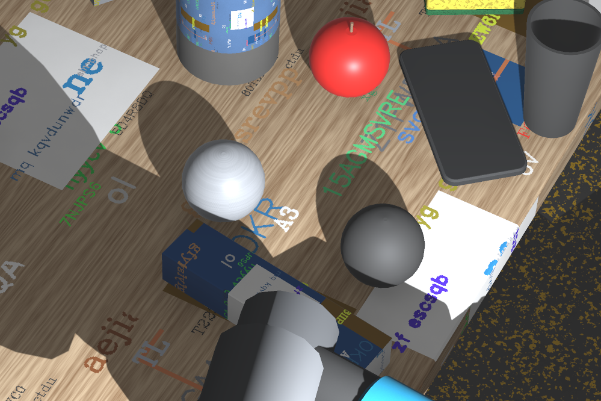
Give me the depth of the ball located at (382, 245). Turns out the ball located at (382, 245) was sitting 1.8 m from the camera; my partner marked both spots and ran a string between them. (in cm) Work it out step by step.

Distance ~ 180.0 cm (given)
No estimate is needed, so the answer is 180.0 cm.
